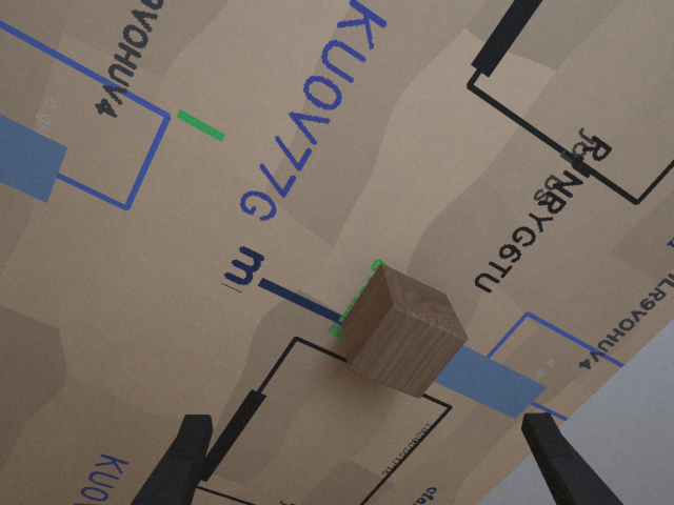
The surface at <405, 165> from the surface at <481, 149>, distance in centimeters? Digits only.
3.4
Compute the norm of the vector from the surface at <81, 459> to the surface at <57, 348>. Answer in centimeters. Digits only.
7.9
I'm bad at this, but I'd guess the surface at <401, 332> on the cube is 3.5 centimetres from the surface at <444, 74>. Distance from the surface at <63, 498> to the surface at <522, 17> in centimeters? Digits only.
35.4
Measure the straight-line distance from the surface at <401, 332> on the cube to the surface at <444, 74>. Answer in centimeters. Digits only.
10.8
